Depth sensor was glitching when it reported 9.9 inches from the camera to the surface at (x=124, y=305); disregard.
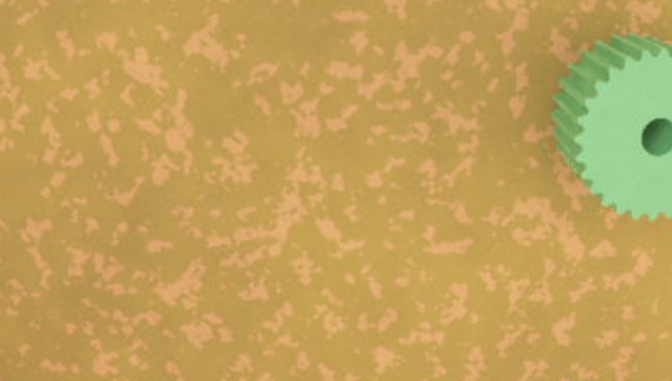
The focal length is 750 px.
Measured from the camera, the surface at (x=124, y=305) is 7.4 inches away.
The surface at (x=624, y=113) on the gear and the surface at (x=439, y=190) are 1.9 inches apart.
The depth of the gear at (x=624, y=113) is 5.7 inches.
